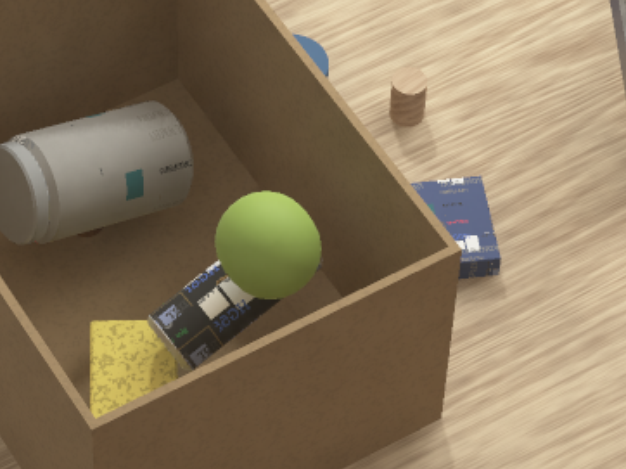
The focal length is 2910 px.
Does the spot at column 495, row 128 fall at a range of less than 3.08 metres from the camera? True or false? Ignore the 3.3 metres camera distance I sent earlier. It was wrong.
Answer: true
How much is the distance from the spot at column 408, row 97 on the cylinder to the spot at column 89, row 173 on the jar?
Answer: around 0.3 metres
